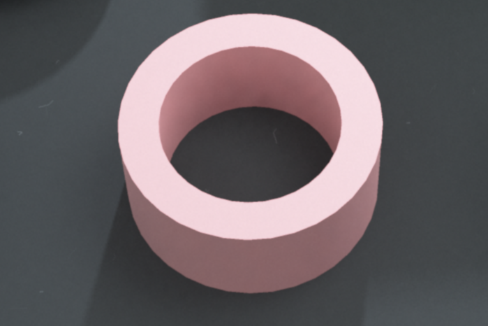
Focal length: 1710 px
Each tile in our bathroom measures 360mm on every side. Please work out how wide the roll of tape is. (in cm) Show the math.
Depth ≈ 70.3 cm
Edge pixels: (119, 143), (379, 163)
Size in pixels = √((379 - 119)² + (163 - 143)²) = 261 px
Real size = depth · size in pixels / focal length = 70.3 · 261 / 1710 = 10.7 cm
